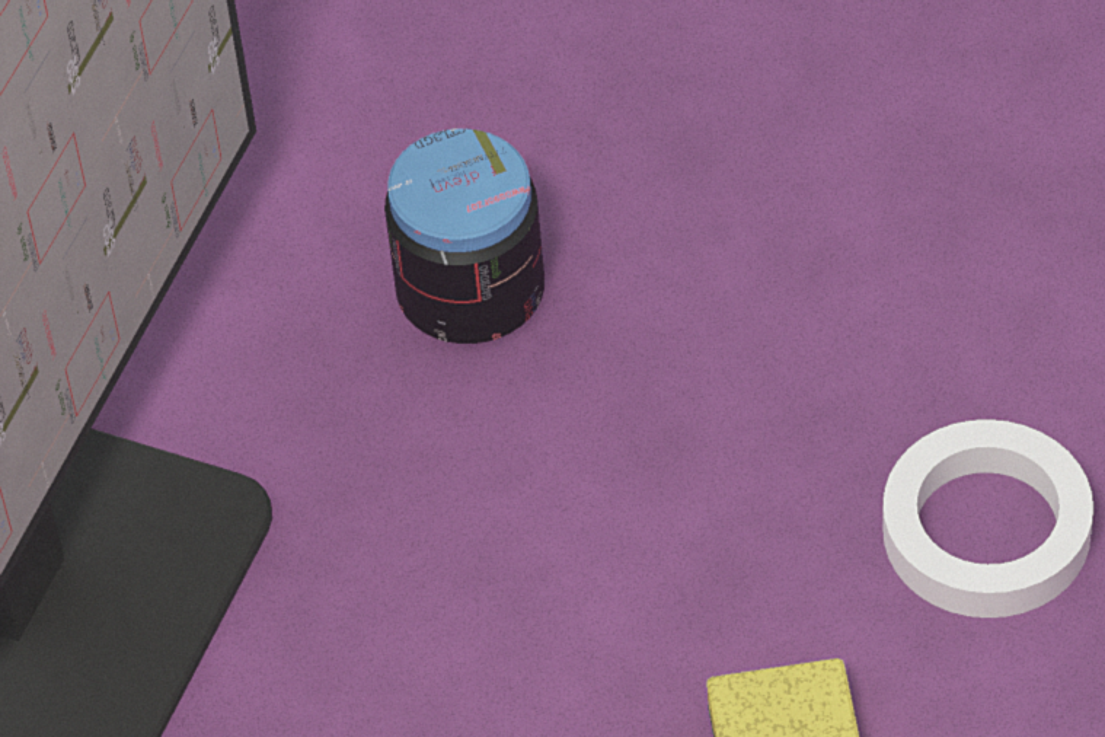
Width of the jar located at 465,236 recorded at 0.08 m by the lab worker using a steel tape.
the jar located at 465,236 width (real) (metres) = 0.08
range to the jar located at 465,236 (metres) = 2.43
